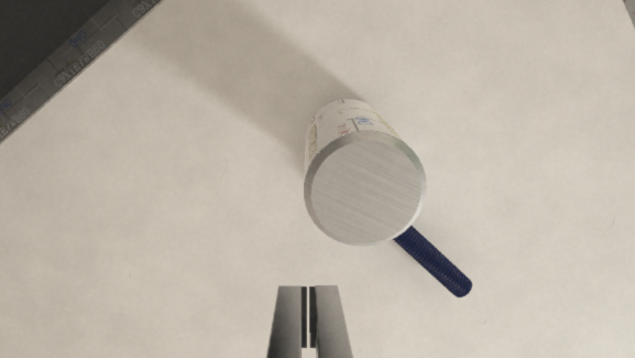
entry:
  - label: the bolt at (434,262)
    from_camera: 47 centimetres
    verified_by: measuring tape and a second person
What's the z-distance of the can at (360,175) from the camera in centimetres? roughly 29.4 centimetres
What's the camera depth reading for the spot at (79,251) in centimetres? roughly 50 centimetres
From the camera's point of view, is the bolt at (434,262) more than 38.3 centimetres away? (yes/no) yes
